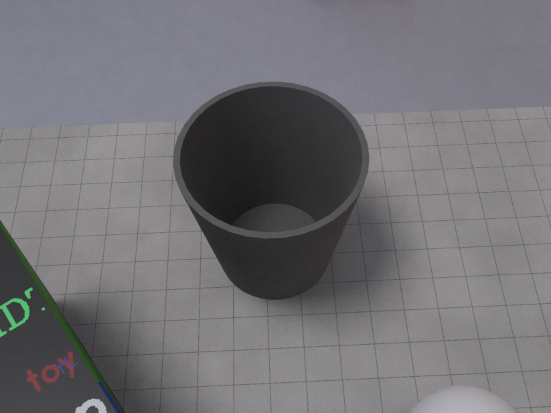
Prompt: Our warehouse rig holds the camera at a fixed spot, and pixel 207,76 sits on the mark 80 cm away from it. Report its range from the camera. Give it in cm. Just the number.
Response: 80

